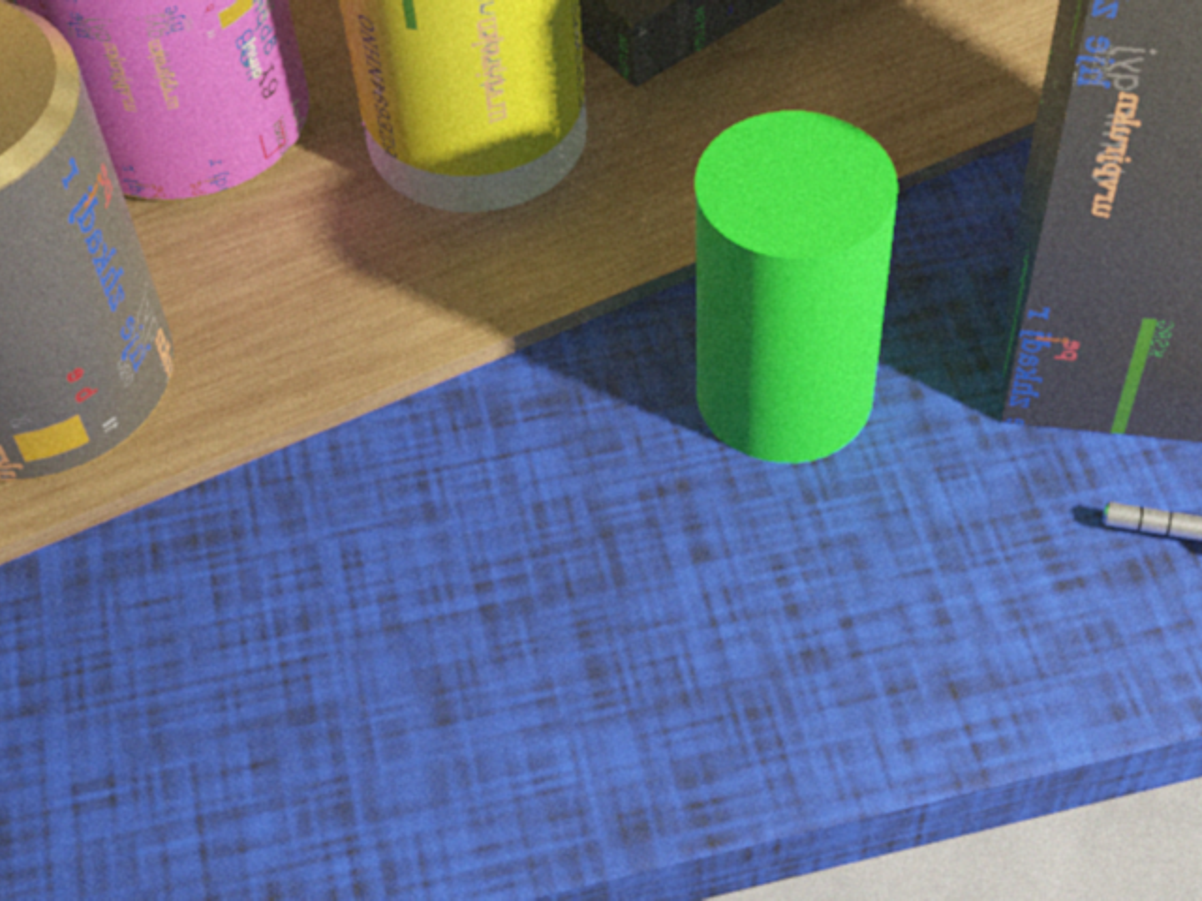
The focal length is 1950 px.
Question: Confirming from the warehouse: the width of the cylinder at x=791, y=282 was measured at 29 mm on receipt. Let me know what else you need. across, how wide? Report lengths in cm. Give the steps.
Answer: Physical size = 2.9 cm, as given
So the width is 2.9 cm.
